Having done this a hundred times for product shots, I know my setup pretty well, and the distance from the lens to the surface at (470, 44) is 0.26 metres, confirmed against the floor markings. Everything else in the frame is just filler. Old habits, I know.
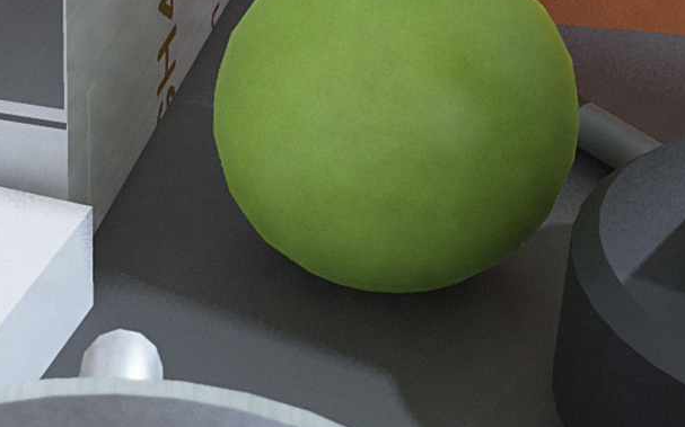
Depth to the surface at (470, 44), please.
0.26 metres
